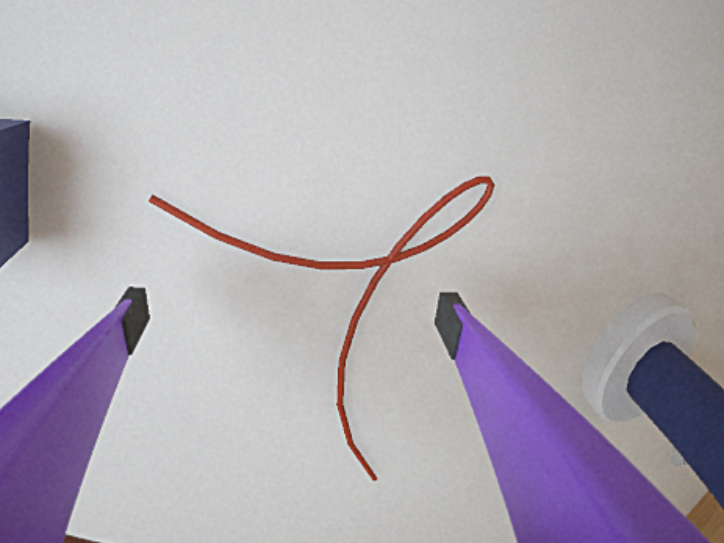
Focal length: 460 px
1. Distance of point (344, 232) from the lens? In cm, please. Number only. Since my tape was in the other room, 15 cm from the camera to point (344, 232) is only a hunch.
19.2
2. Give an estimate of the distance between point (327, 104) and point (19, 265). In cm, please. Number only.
15.1
